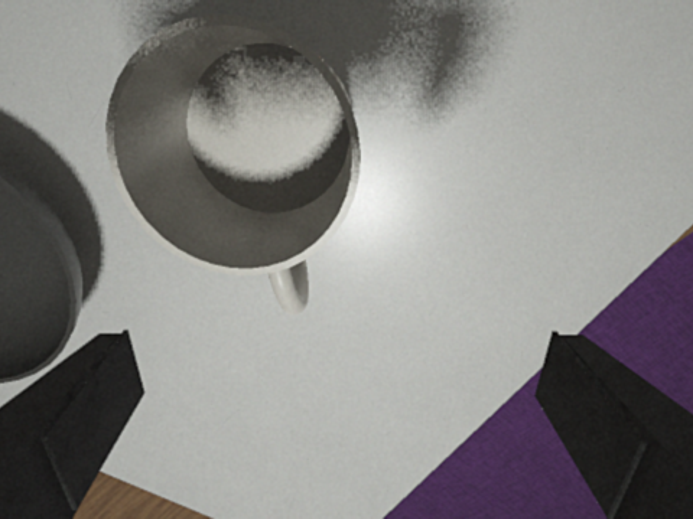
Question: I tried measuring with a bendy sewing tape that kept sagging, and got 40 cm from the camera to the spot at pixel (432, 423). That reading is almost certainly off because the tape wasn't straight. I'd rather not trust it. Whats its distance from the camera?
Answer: 30.1 cm.

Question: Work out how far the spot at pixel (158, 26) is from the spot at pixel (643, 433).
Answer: 23.6 cm.

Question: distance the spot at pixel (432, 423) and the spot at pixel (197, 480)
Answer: 19.4 cm.

